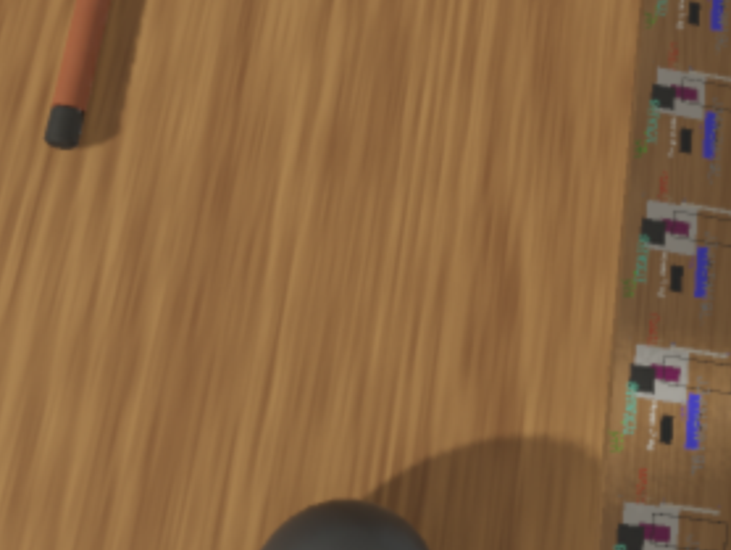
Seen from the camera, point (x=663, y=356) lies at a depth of 107.2 centimetres.
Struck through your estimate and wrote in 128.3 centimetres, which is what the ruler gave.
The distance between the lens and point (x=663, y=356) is 128.3 centimetres.
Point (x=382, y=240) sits 33.7 centimetres from the camera.
